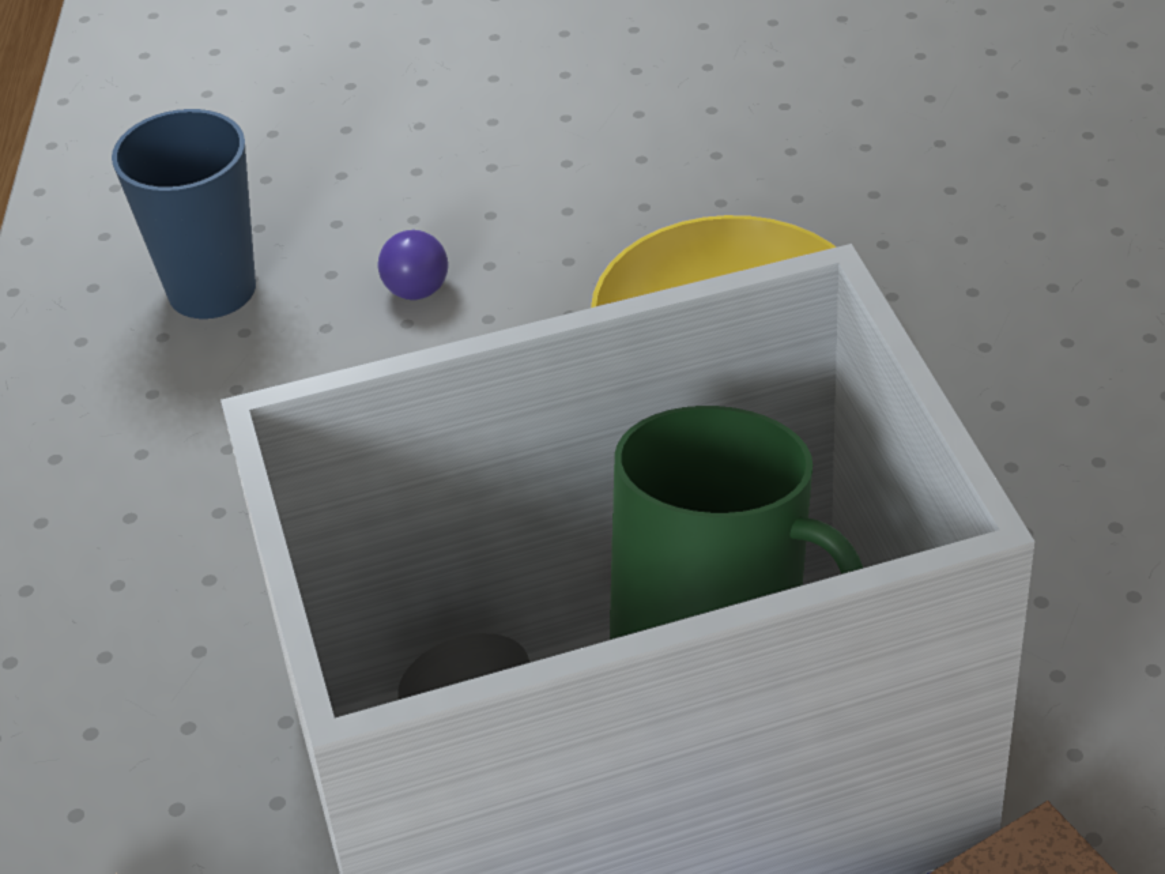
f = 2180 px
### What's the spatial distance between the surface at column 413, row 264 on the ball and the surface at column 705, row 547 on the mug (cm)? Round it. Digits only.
44

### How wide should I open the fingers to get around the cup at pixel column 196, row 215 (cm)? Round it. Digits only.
7

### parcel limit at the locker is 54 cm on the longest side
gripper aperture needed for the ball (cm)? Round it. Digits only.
4

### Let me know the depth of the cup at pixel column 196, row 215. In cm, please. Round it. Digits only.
127

